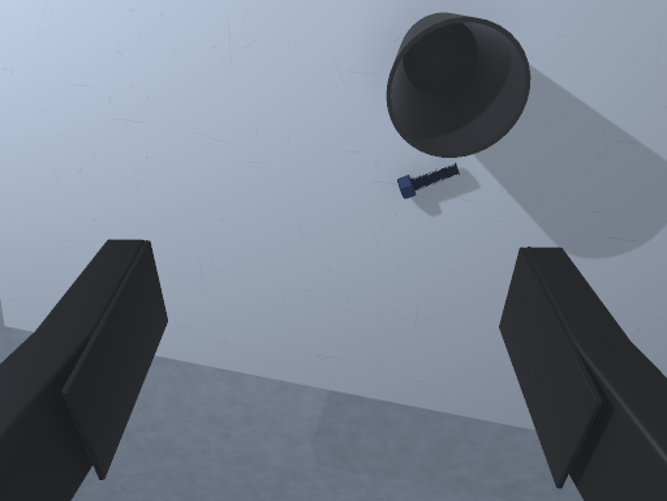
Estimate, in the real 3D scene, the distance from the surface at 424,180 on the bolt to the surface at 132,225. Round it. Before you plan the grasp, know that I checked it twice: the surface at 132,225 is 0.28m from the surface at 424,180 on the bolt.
It comes to 0.28m.

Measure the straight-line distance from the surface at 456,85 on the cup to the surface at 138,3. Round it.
Straight line: 0.25m.

